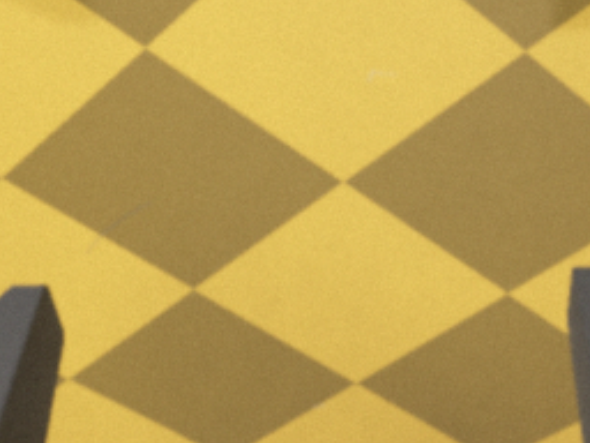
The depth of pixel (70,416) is 20.5 centimetres.
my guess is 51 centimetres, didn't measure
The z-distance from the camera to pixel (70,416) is 20.5 centimetres.
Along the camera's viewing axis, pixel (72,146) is 15.8 centimetres out.
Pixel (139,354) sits 19 centimetres from the camera.
